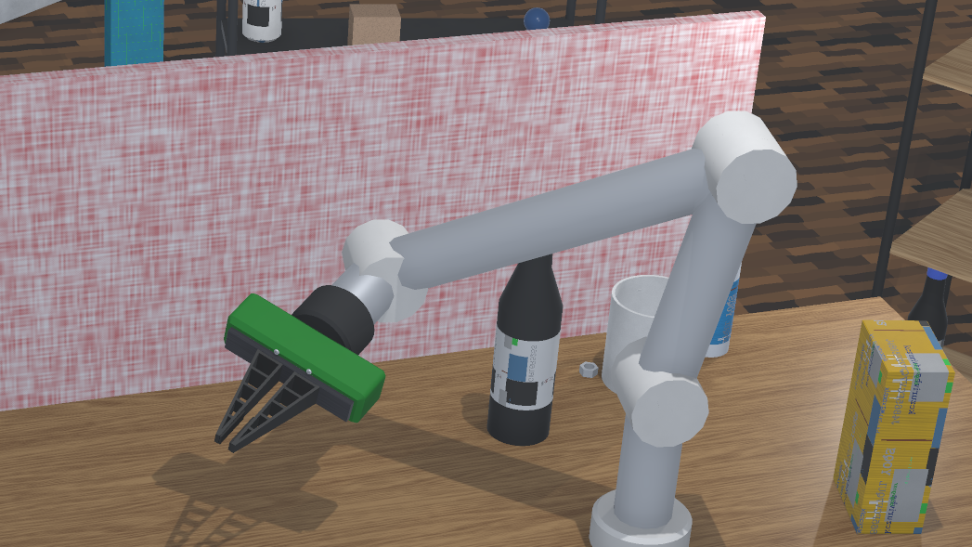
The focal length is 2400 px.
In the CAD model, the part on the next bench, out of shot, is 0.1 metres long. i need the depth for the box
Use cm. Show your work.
Real size ≈ 19.6 cm
Edges: (874, 533), (913, 321)
Apparent size = √((913 − 874)² + (533 − 321)²) = 216 px
Distance = focal length × real size / apparent size = 2400 × 19.6 / 216 = 217.8 cm
